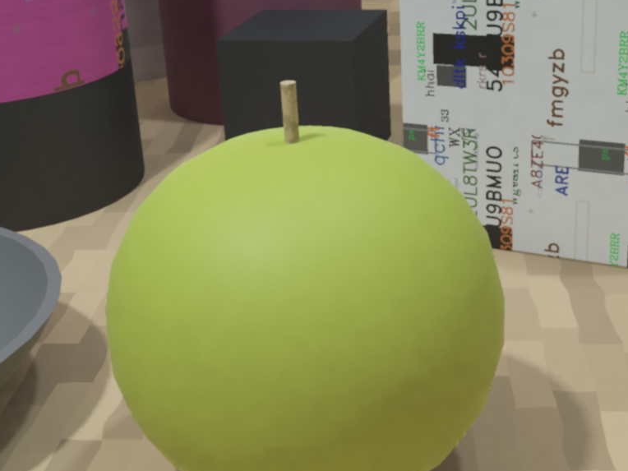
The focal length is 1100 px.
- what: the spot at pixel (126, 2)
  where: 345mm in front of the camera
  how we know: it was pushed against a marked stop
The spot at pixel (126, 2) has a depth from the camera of 345mm.
